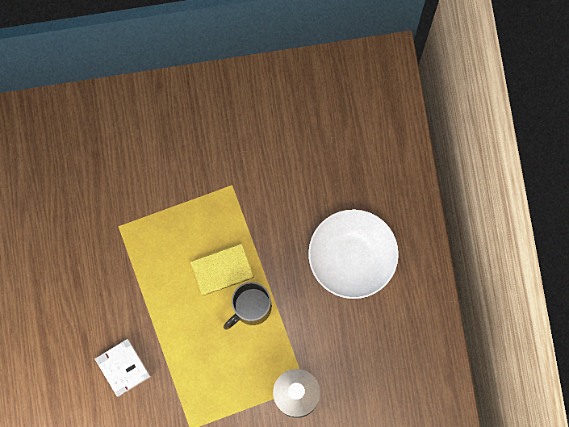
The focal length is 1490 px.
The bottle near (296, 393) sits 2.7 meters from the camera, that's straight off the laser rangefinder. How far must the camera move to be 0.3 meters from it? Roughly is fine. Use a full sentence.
That would be 2.4 meters.
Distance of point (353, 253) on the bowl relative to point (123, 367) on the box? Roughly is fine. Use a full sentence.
Between point (123, 367) on the box and point (353, 253) on the bowl, the distance is 0.5 meters.
